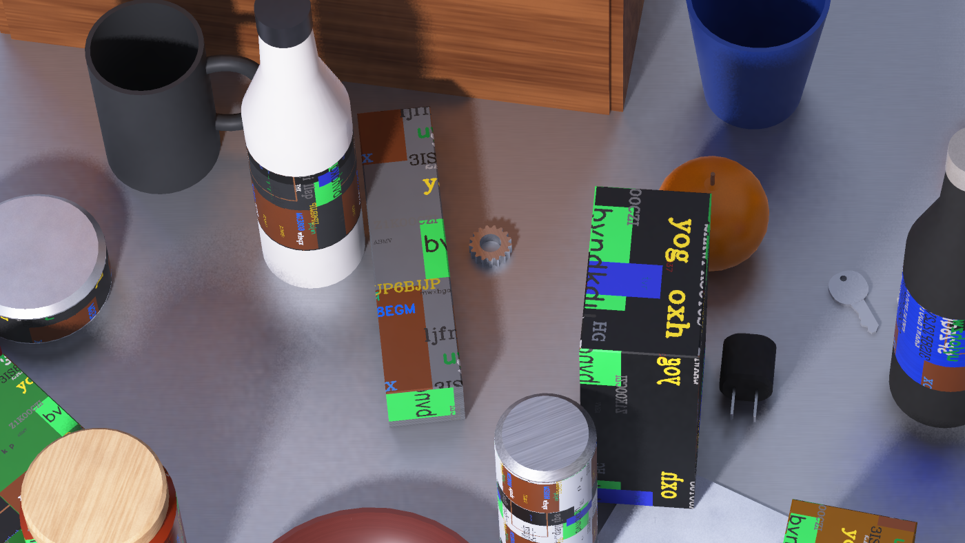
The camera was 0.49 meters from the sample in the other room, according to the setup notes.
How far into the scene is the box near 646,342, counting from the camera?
1.83 meters
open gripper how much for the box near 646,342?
0.06 meters
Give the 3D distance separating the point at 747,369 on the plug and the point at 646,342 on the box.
0.16 meters
